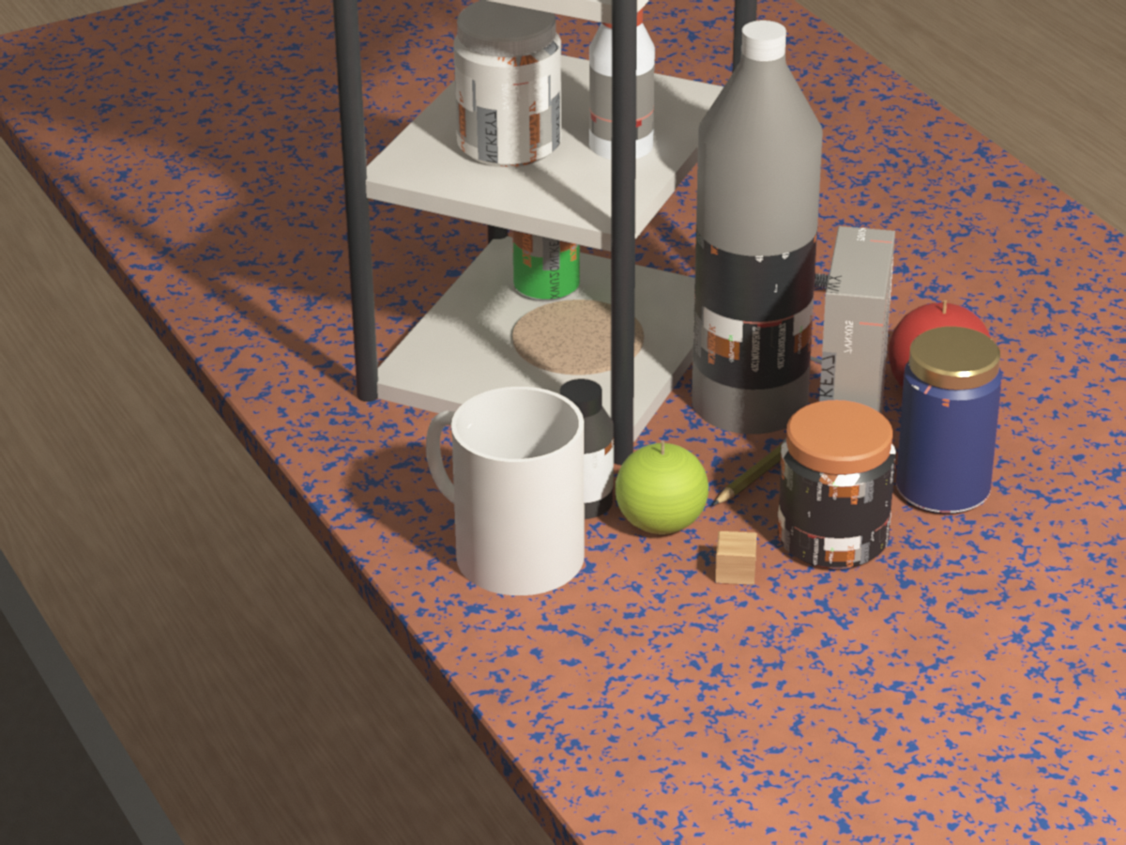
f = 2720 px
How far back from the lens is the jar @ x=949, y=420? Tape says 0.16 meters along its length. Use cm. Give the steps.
Actual span = 16.0 cm (given)
Opposite edges: (939, 513), (958, 327)
Span in the image = √((958 − 939)² + (513 − 327)²) = 187 px
Depth = focal length × actual span ÷ span in the image = 2720 × 16.0 ÷ 187 = 232.7 cm
